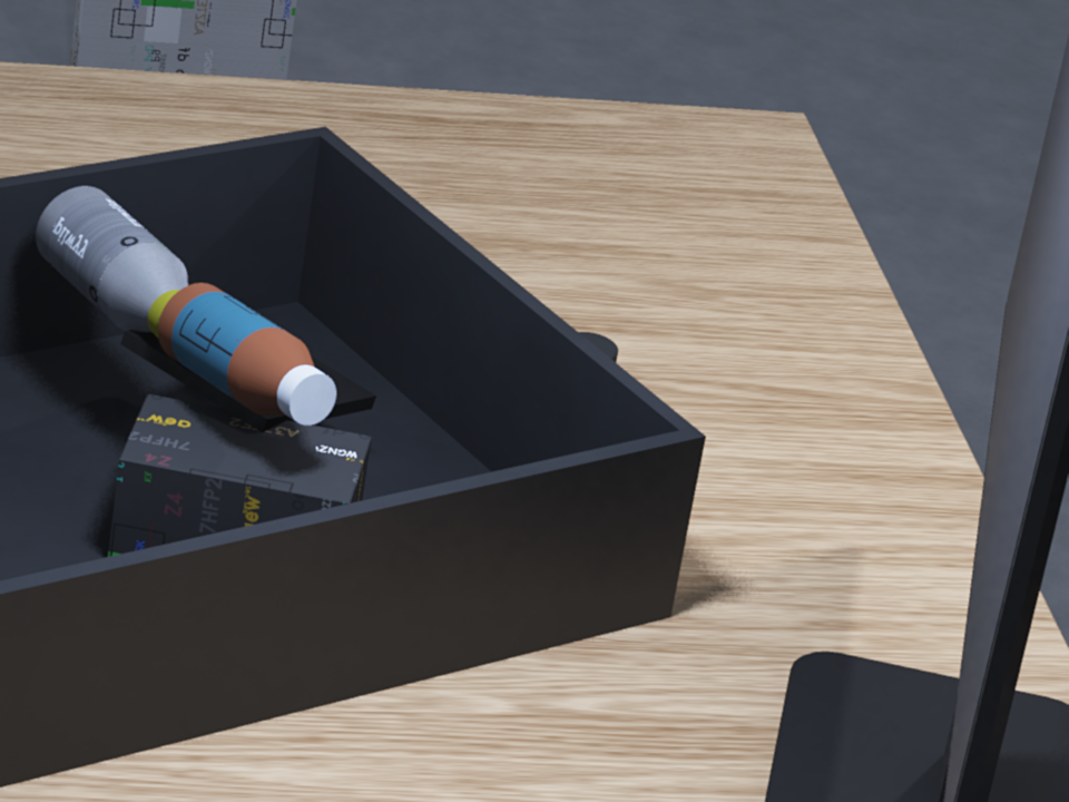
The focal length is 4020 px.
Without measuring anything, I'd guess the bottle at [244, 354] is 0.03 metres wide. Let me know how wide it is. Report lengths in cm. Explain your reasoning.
Distance from the camera ≈ 222.1 cm
Opposite edges: (225, 392), (271, 322)
Size in pixels = √((271 − 225)² + (392 − 322)²) = 84 px
True size = distance from the camera × size in pixels / focal length = 222.1 × 84 / 4020 = 4.6 cm
